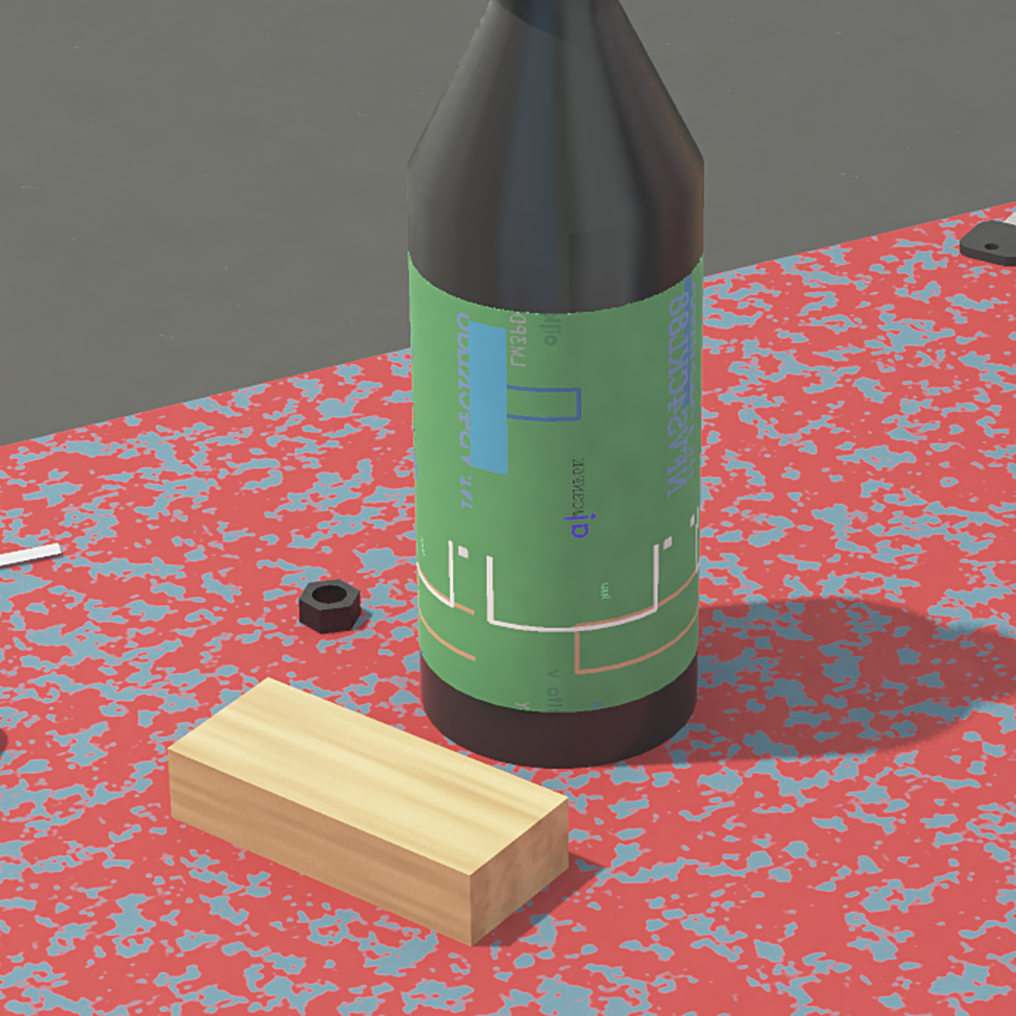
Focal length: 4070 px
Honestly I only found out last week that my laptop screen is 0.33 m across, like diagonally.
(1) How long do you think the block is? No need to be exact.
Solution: 0.09 m
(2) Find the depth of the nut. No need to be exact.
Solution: 0.95 m
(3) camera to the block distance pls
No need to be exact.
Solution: 0.86 m
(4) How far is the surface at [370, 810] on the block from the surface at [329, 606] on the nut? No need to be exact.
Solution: 0.1 m
